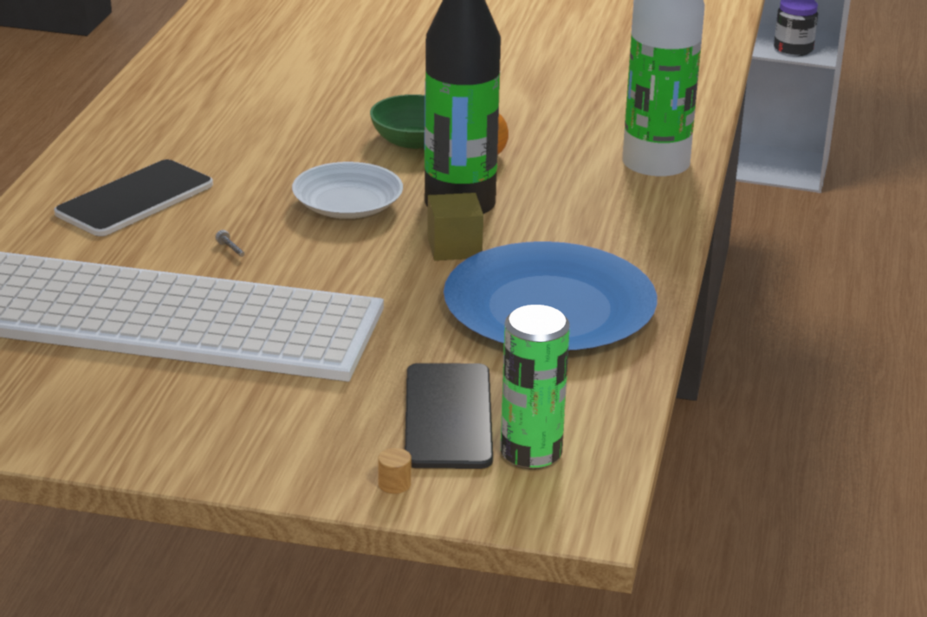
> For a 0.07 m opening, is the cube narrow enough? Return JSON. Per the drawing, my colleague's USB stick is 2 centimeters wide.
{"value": true}
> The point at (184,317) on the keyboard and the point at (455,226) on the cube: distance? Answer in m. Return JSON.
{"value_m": 0.29}
